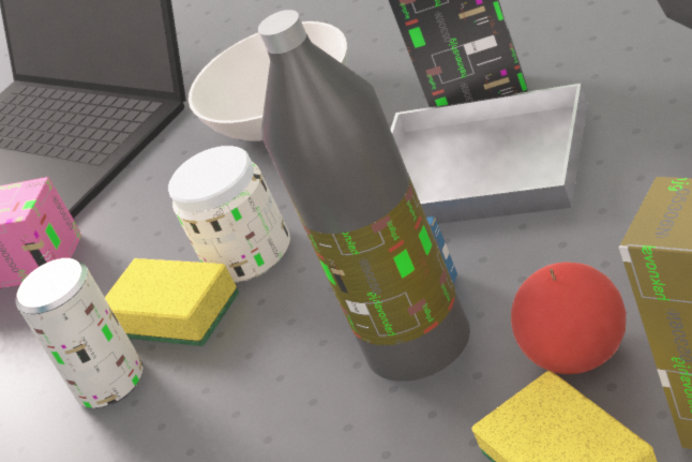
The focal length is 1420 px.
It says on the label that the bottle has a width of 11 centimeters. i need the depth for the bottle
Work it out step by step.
Real size = 11.0 cm (from the question)
Opposite edges: (300, 218), (406, 169)
Size in the image = √((406 − 300)² + (218 − 169)²) = 117 px
Depth = focal length × real size / size in the image = 1420 × 11.0 / 117 = 133.5 cm
